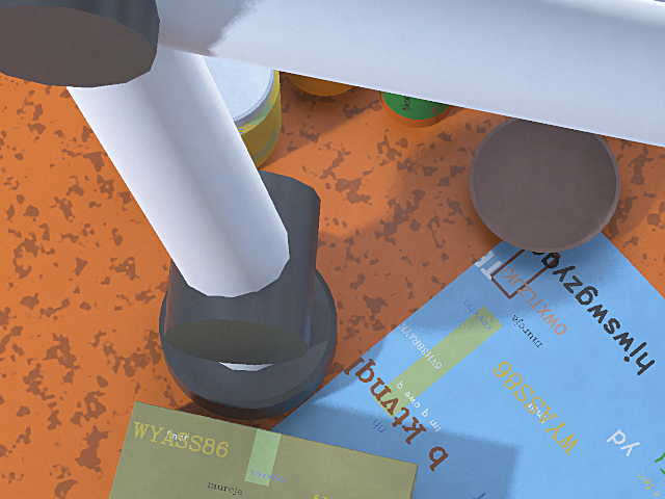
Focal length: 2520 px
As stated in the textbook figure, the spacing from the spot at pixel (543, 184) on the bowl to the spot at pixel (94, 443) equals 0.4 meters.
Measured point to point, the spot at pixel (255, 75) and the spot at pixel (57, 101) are 0.2 meters apart.
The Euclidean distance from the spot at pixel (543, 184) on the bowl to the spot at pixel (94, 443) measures 0.4 meters.
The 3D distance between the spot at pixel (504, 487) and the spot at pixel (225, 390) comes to 0.2 meters.
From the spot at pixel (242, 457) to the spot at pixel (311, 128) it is 0.3 meters.
